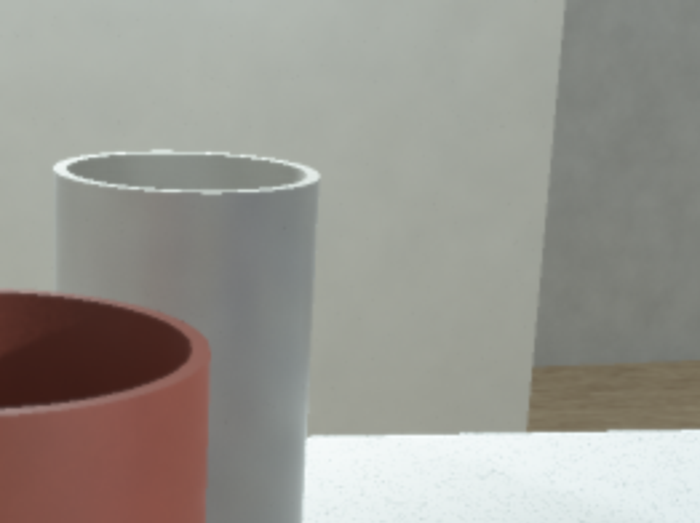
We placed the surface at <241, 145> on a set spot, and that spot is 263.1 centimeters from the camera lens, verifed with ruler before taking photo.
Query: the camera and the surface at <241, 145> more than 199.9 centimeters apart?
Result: yes
